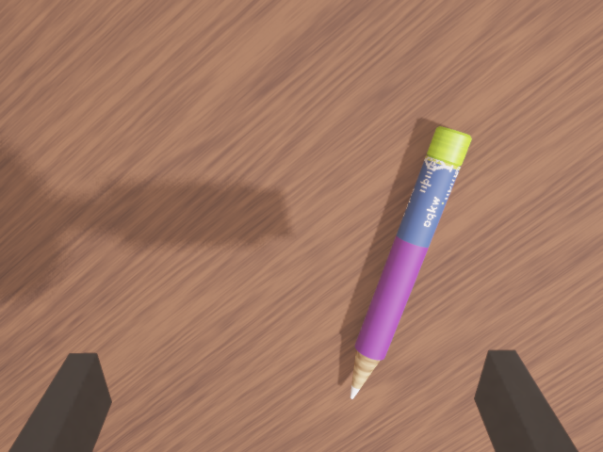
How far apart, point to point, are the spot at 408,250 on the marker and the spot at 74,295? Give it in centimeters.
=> The 3D distance between the spot at 408,250 on the marker and the spot at 74,295 comes to 16 centimeters.
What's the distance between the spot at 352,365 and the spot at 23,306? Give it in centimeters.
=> The vector from the spot at 352,365 to the spot at 23,306 has a length of 16 centimeters.
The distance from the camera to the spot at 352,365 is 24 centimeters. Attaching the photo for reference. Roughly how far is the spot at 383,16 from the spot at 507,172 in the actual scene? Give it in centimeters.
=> The distance from the spot at 383,16 to the spot at 507,172 is 9 centimeters.
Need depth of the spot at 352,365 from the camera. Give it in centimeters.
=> The spot at 352,365 is at a depth of 24 centimeters.
